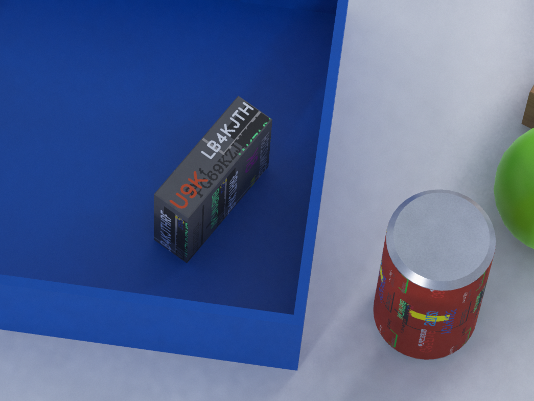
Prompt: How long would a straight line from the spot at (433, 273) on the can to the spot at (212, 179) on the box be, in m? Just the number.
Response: 0.16

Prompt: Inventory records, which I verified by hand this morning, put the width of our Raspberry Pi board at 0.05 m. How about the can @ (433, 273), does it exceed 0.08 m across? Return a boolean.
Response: False

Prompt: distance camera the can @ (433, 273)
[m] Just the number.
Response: 1.82

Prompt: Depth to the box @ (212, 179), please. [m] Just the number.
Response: 1.89

